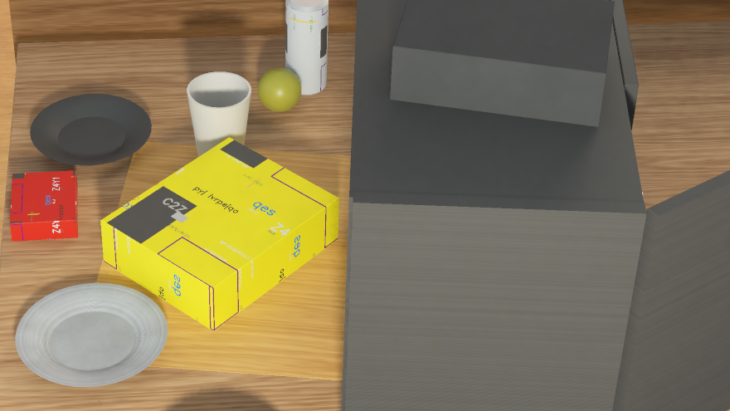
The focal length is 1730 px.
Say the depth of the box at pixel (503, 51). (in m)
1.59
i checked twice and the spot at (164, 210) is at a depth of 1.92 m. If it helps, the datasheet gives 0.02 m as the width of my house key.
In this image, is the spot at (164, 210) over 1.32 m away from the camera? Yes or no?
Yes.
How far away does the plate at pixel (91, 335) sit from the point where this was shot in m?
1.85
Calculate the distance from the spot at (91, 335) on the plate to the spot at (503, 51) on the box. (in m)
0.57
